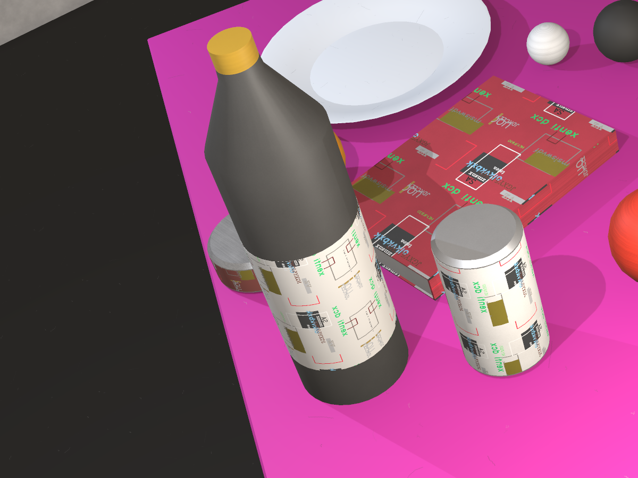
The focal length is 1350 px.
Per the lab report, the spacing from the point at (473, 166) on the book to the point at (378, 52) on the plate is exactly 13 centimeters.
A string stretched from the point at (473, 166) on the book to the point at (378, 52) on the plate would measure 13 centimeters.
